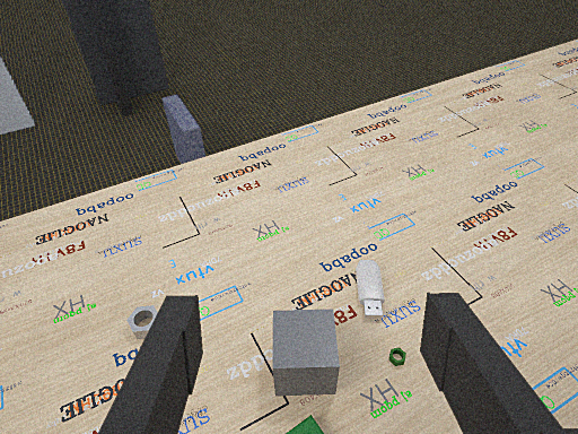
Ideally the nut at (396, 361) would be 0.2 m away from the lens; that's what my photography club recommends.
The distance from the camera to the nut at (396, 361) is 0.266 m.
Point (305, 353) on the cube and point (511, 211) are 0.237 m apart.
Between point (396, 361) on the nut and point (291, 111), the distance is 1.946 m.
